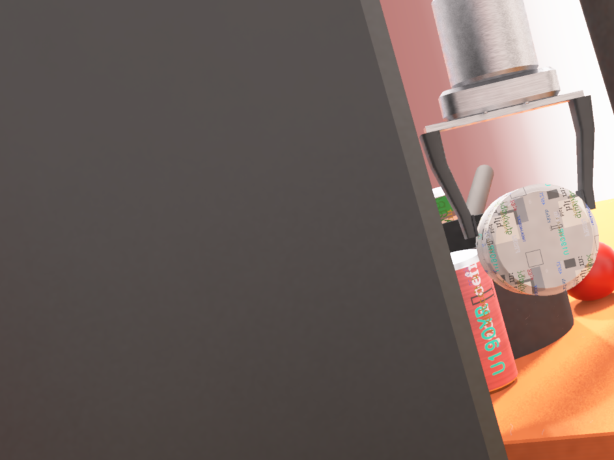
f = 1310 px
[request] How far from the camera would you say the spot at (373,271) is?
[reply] 69.1 centimeters.
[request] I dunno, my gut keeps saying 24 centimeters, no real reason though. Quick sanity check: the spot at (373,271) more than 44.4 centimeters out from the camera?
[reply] Yes.
